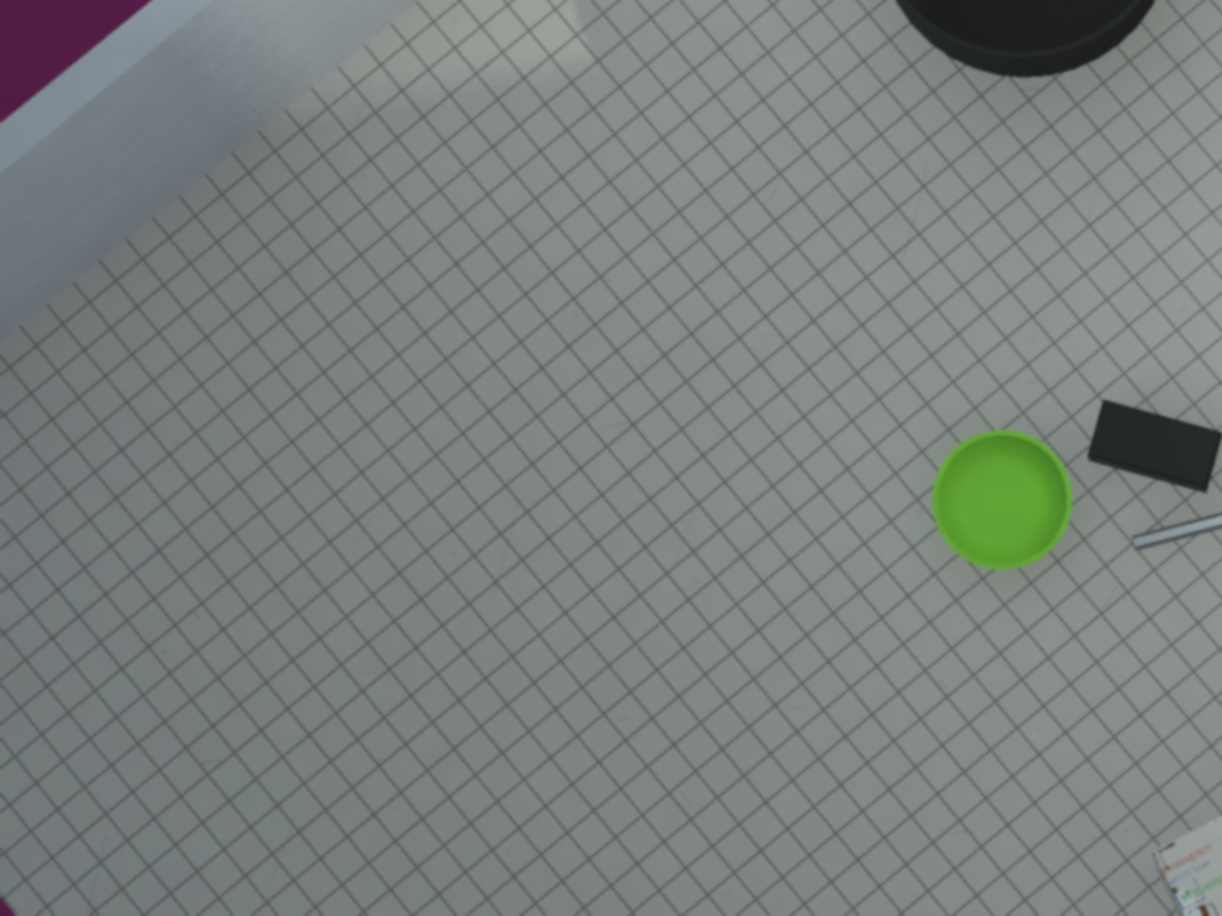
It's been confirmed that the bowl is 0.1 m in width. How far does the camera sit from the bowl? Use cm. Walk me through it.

Actual size = 10.0 cm, as given
Endpoints: (932, 499), (1070, 499)
Size in the image = 1070 - 932 = 138 px
Focal length ~ 8320 px
Depth = focal length * actual size / size in the image = 8320 * 10.0 / 138 = 602.9 cm
